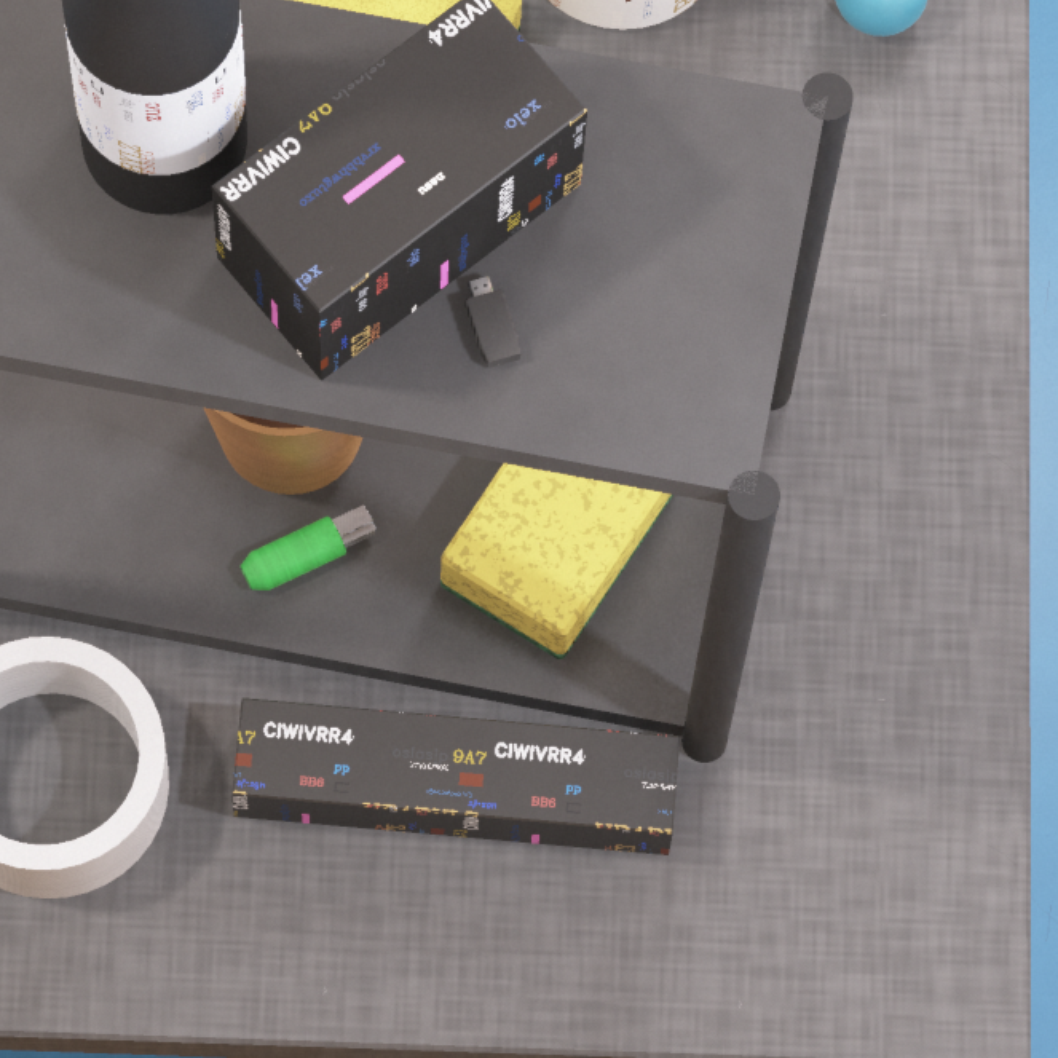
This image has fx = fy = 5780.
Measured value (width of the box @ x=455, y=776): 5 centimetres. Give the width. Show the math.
True span = 5.0 cm (your figure)
So the width is 5.0 cm.
